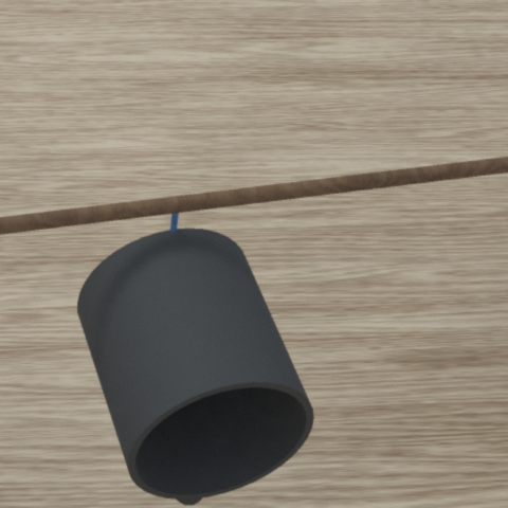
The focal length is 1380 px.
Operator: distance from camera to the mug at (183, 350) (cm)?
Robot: 50.3 centimeters
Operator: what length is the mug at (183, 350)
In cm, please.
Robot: 10.6 centimeters
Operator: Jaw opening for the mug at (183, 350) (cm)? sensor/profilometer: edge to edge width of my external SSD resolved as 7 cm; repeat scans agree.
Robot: 7 centimeters
